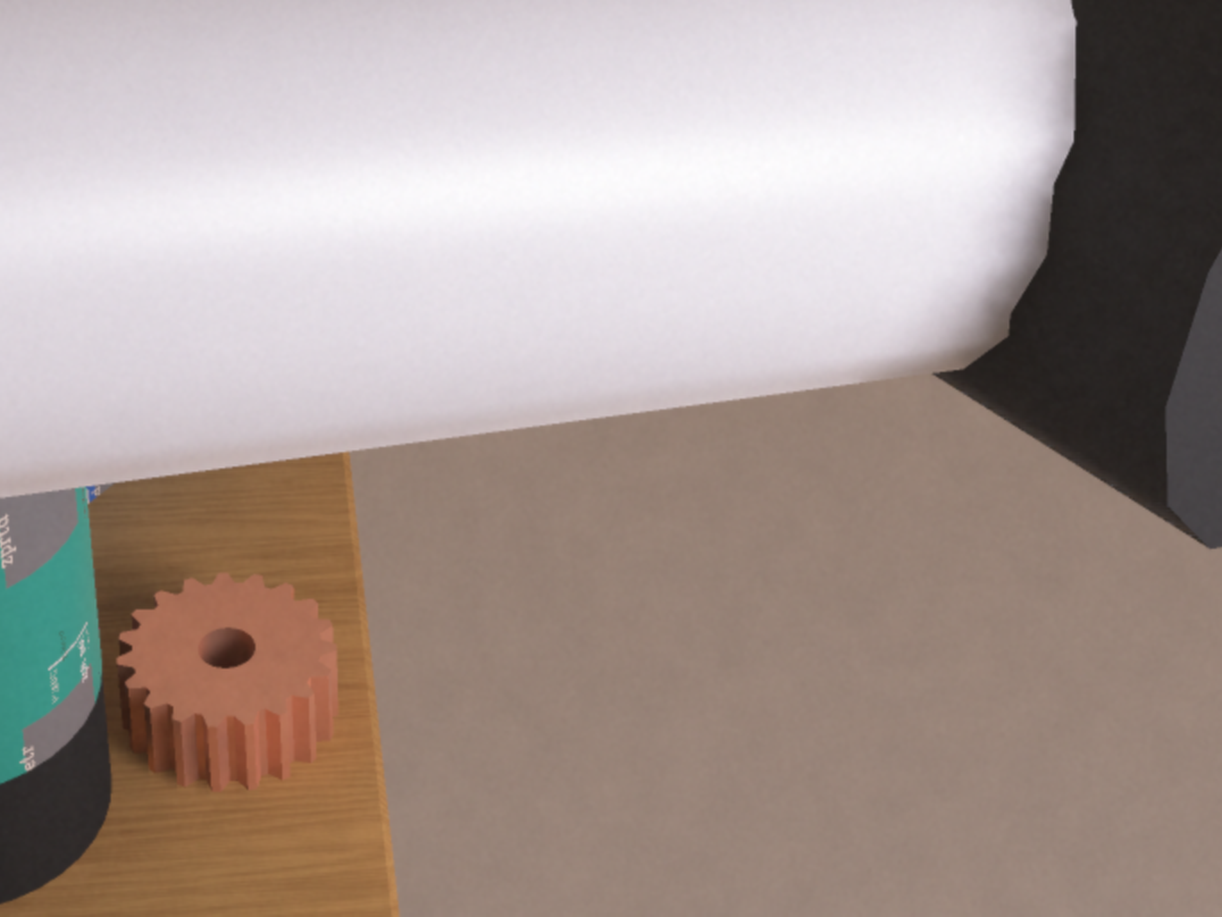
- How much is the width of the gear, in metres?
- 0.053 m
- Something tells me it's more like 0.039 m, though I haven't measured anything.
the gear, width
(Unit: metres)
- 0.053 m
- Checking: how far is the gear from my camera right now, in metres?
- 0.806 m
